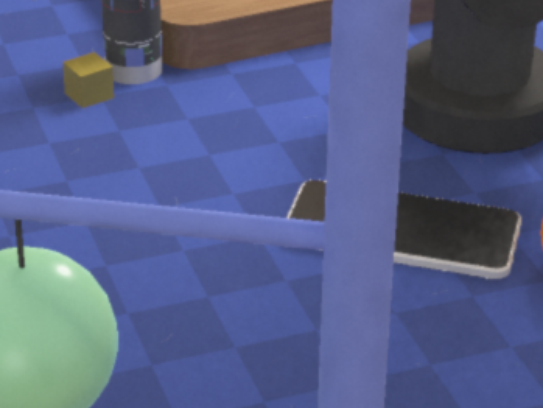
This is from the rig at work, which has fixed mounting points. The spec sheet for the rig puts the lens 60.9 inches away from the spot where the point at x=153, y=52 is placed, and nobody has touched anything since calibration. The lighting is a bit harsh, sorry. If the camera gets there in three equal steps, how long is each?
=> 20.3 inches.
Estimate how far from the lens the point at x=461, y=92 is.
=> ~57.6 inches.
